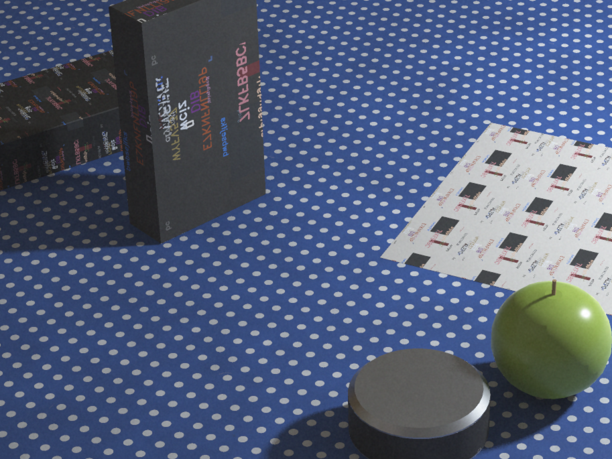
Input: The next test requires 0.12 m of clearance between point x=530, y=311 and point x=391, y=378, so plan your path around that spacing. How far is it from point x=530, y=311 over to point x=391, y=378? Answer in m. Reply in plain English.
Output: Around 0.093 m.
